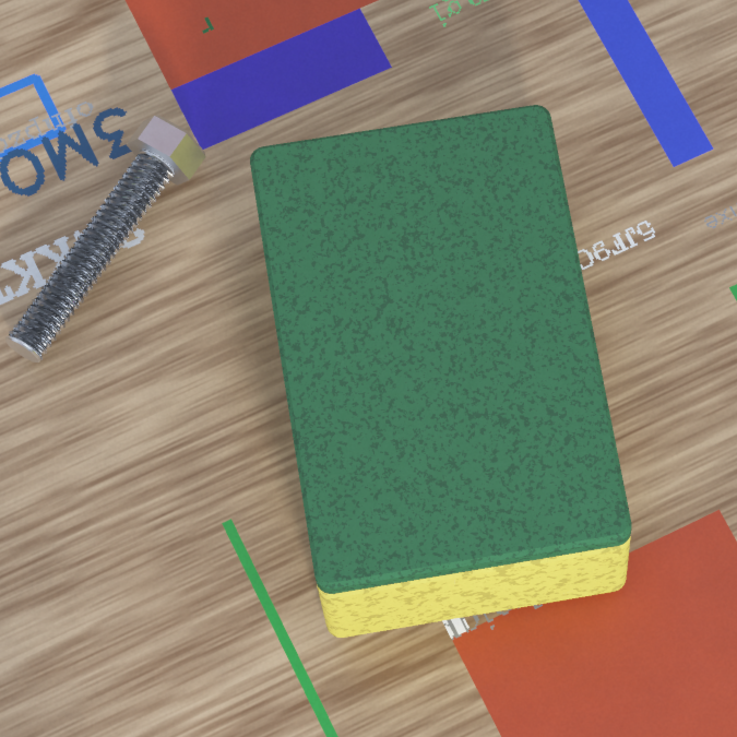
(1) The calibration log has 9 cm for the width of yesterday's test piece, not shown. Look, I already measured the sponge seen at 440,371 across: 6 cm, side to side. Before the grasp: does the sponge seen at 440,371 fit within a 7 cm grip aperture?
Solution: Yes
